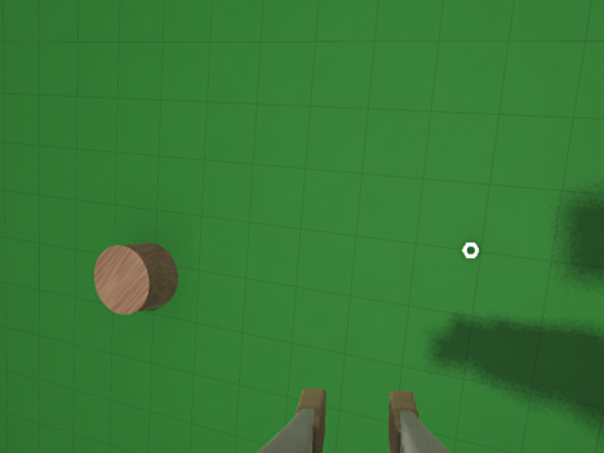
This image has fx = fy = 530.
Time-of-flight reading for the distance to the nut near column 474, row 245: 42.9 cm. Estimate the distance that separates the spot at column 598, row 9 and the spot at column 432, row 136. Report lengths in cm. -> 15
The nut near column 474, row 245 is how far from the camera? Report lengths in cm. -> 42.9
